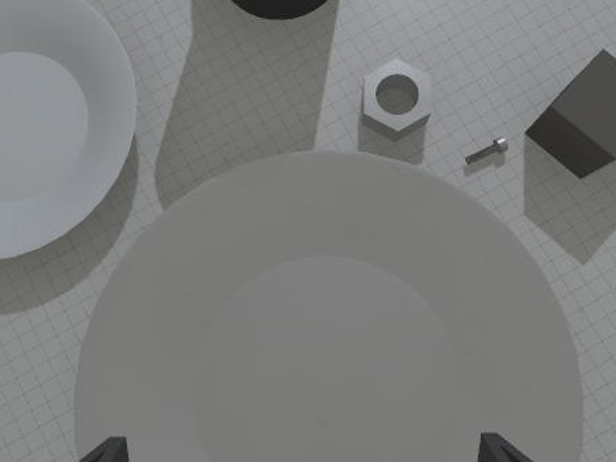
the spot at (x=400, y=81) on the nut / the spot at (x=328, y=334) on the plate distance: 13cm
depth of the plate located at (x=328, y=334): 26cm
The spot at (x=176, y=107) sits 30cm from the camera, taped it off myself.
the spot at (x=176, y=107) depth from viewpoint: 30cm
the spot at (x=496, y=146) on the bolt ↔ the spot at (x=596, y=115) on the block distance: 5cm
